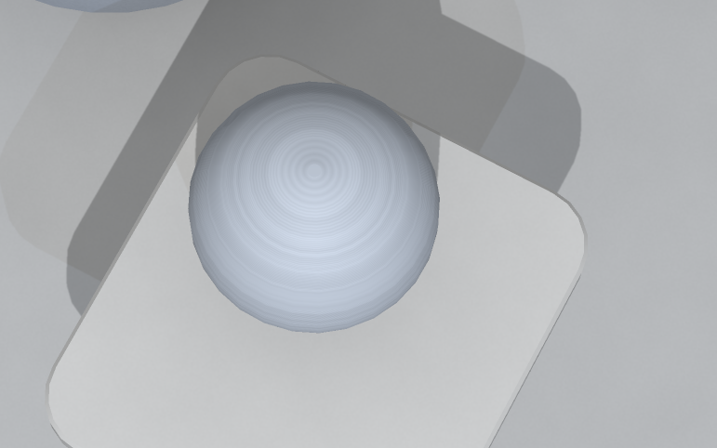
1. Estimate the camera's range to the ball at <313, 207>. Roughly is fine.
64 cm.
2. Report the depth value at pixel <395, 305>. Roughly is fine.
69 cm.
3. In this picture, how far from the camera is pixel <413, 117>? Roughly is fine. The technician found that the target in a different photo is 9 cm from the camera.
78 cm.
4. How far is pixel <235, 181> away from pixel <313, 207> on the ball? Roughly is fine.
2 cm.
